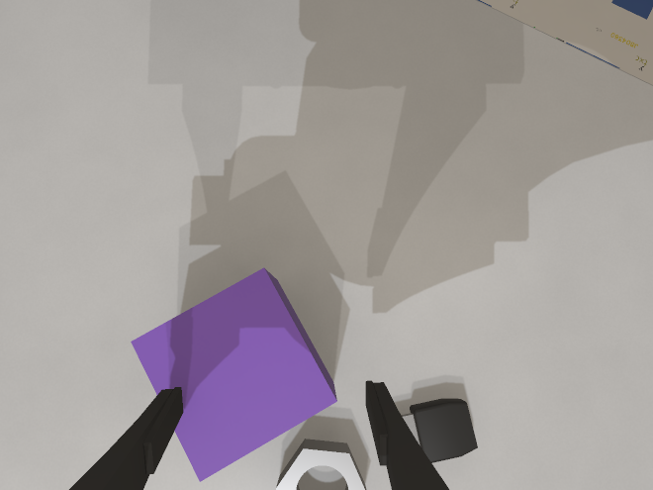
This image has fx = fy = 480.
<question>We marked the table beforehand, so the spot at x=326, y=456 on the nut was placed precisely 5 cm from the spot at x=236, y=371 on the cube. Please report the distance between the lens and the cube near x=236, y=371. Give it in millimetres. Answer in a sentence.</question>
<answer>The distance from the camera to the cube near x=236, y=371 is 138 mm.</answer>
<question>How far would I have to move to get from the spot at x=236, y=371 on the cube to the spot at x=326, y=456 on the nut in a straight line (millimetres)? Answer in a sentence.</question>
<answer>From the spot at x=236, y=371 on the cube to the spot at x=326, y=456 on the nut it is 50 mm.</answer>
